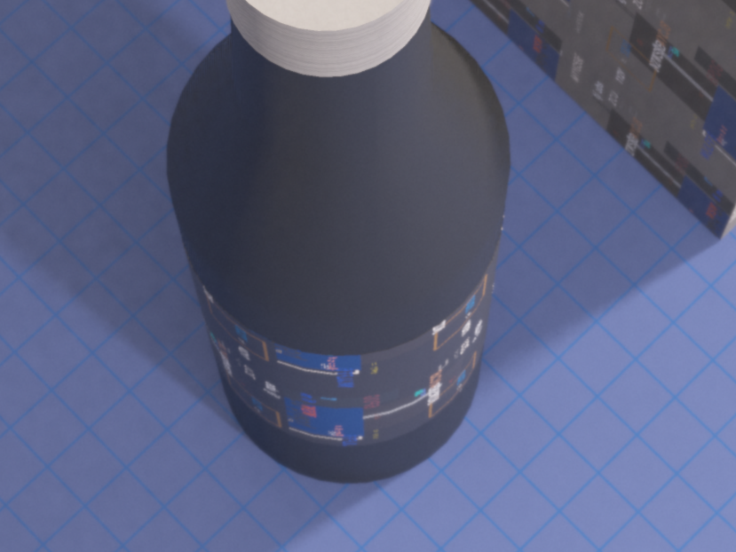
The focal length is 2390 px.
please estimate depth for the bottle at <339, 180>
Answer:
37.6 cm.
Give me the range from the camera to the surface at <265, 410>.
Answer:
49.1 cm.
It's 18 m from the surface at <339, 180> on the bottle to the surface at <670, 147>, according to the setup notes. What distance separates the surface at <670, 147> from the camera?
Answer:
53.5 cm.
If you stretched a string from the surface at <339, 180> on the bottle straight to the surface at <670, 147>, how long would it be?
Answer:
About 17.6 cm, going by the photo. Is 18 m a typo?
